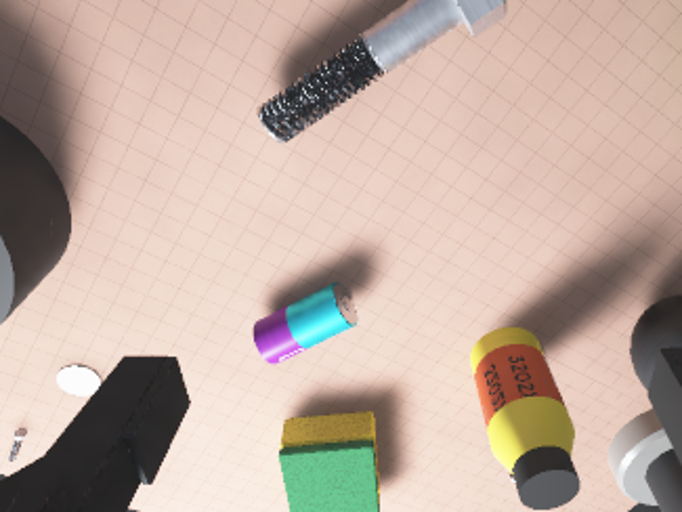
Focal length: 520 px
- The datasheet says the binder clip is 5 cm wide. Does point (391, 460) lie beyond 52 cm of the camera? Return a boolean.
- false
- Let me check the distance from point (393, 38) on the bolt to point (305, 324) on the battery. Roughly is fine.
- 15 cm
